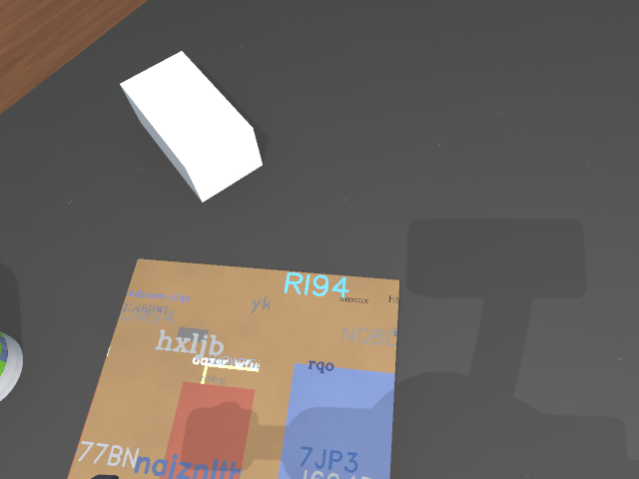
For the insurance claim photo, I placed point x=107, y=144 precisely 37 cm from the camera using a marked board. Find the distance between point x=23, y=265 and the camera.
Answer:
Roughly 32.5 cm
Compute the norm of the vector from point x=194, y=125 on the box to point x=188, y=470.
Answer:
Roughly 19.9 cm
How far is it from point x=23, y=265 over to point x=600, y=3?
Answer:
Roughly 47.1 cm
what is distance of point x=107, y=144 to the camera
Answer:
37 cm
